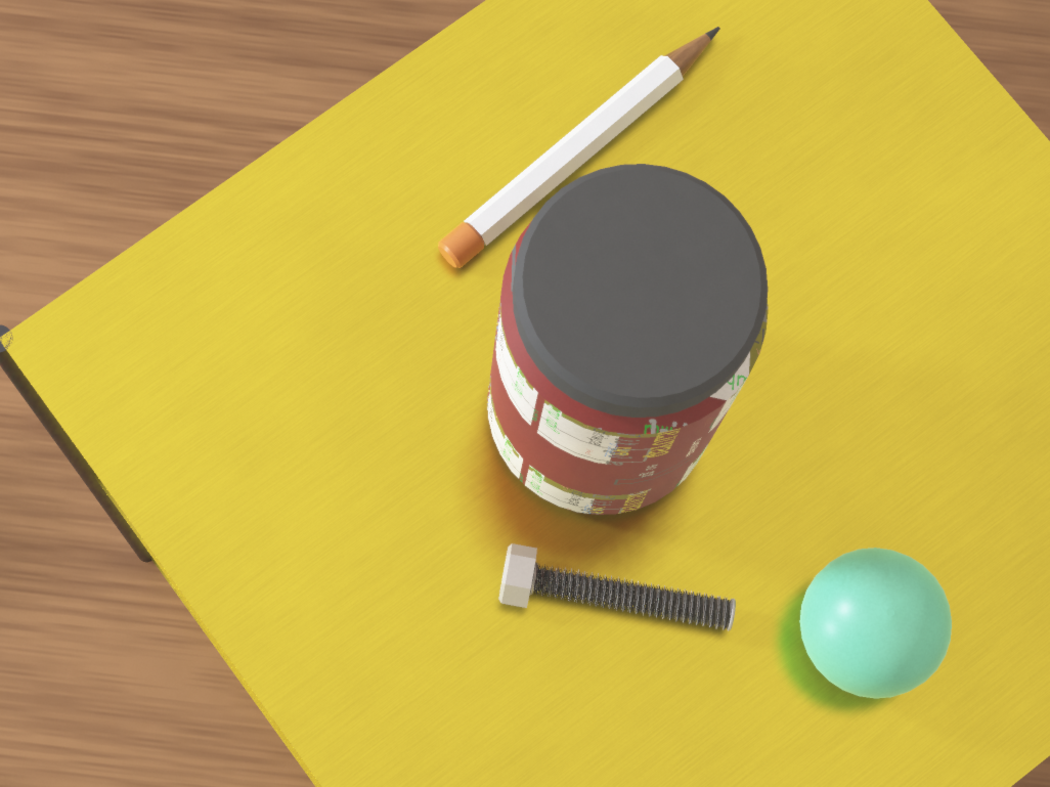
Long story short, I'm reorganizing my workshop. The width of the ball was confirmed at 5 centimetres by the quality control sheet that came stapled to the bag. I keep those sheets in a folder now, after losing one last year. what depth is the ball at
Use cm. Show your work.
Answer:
Actual size ~ 5.0 cm, as given
Endpoints: (823, 570), (930, 677)
Apparent size = sqrt((930 - 823)**2 + (677 - 570)**2) = 151 px
Focal length ~ 2280 px
Distance from the camera = focal length * actual size / apparent size = 2280 * 5.0 / 151 = 75.5 cm
